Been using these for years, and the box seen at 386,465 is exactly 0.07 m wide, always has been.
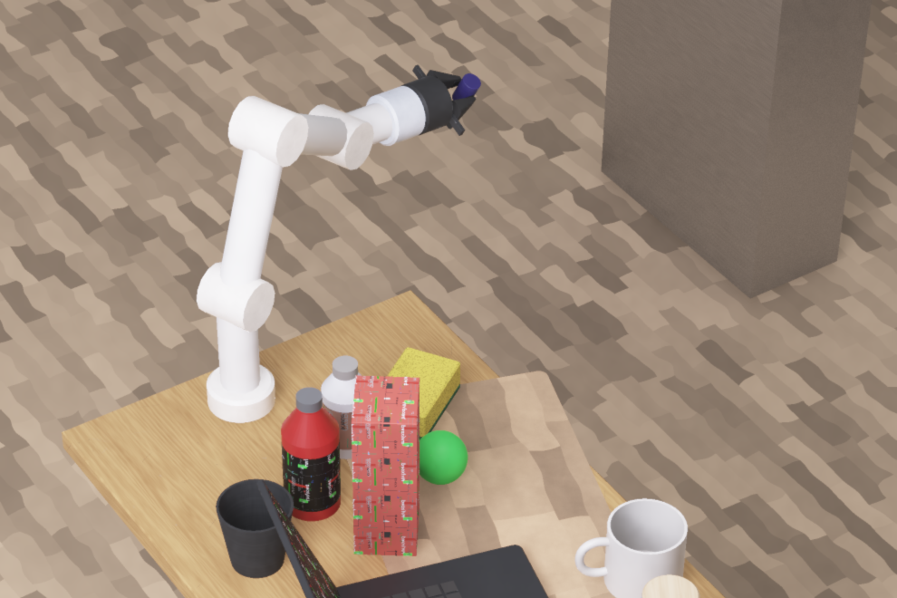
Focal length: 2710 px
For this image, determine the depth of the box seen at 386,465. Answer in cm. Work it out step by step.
Physical size = 7.0 cm, as given
Opposite edges: (352, 466), (419, 466)
Apparent size = 419 - 352 = 67 px
Distance = focal length * physical size / apparent size = 2710 * 7.0 / 67 = 283.1 cm
